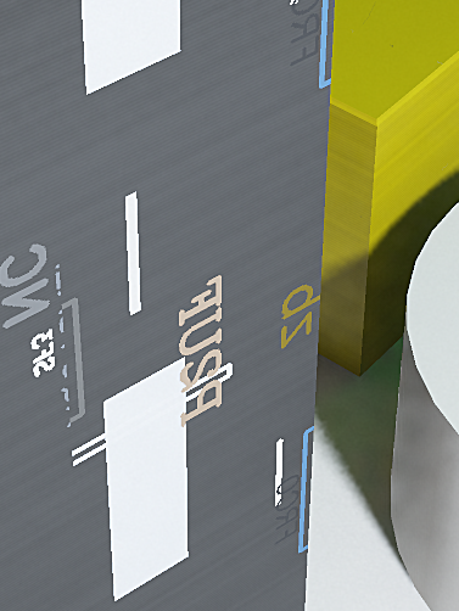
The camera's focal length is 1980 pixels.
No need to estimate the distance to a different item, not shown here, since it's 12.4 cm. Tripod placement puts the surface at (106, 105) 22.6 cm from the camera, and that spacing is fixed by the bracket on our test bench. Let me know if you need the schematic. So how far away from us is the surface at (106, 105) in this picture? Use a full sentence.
Along the camera's viewing axis, the surface at (106, 105) is 22.6 cm out.
